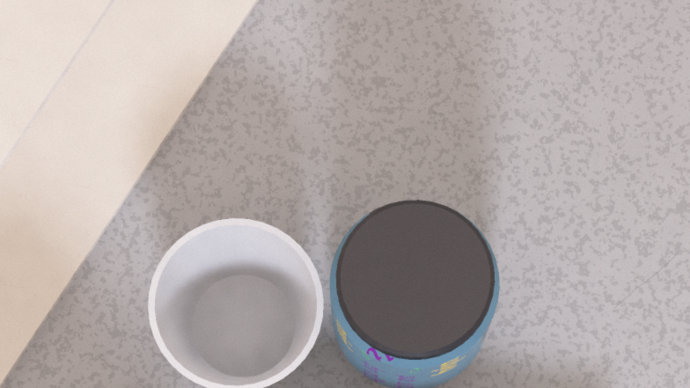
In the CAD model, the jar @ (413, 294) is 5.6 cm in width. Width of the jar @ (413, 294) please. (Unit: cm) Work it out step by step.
True span ≈ 5.6 cm, as given
There's nothing to calculate: the width is 5.6 cm.
